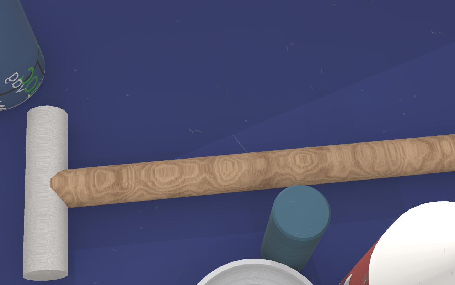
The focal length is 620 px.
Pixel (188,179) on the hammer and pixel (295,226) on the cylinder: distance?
approximately 0.095 meters
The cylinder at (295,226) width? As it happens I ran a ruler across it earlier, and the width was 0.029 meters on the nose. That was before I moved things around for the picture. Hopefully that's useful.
0.029 meters
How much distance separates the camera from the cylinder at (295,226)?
approximately 0.319 meters
